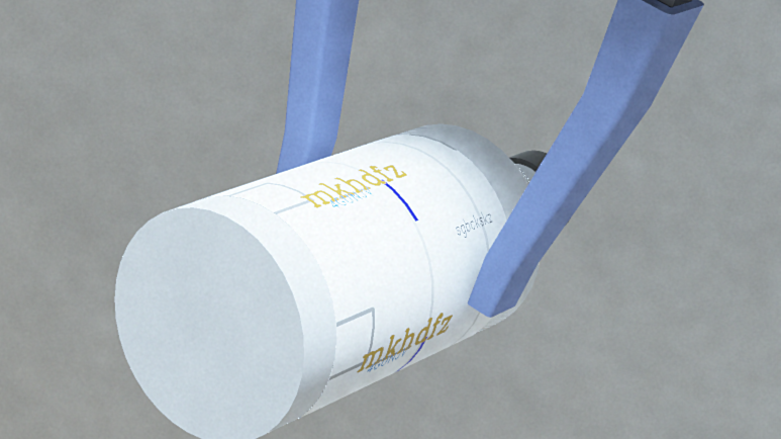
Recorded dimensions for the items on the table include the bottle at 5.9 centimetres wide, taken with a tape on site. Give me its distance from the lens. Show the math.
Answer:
True span = 5.9 cm (given)
Edge pixels: (306, 164), (377, 379)
Span in the image = √((377 − 306)² + (379 − 164)²) = 226 px
Focal length ≈ 2190 px
Depth = focal length × true span ÷ span in the image = 2190 × 5.9 ÷ 226 = 57.2 cm
